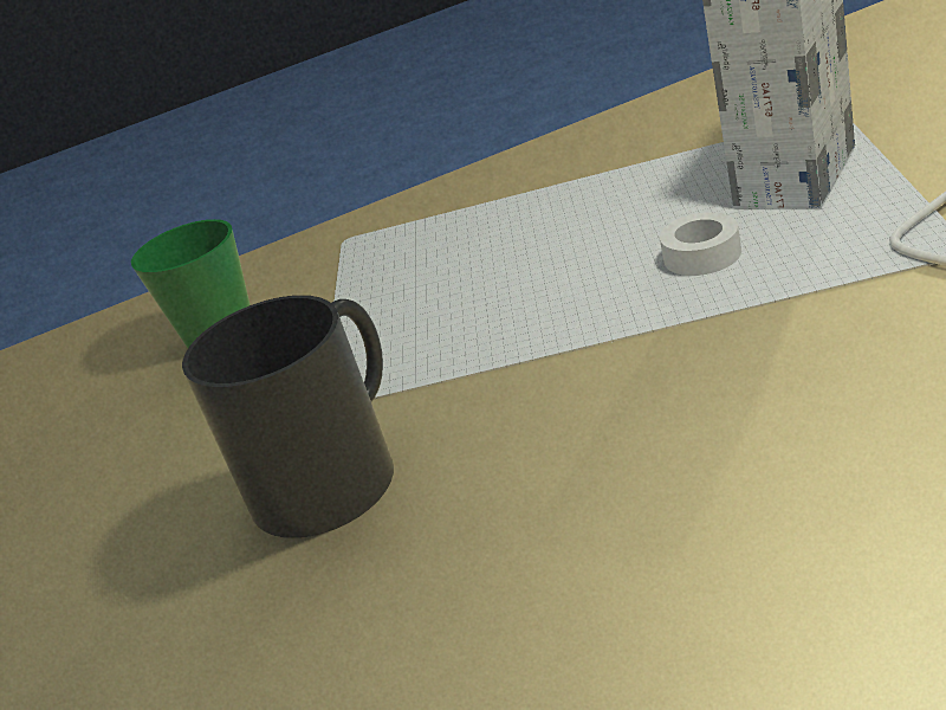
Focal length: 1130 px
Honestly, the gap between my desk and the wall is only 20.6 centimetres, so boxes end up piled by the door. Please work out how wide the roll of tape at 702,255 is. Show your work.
Depth ≈ 74.5 cm
Opposite edges: (663, 250), (739, 237)
Size in pixels = √((739 - 663)² + (250 - 237)²) = 77 px
Real size = depth · size in pixels / focal length = 74.5 · 77 / 1130 = 5.1 cm
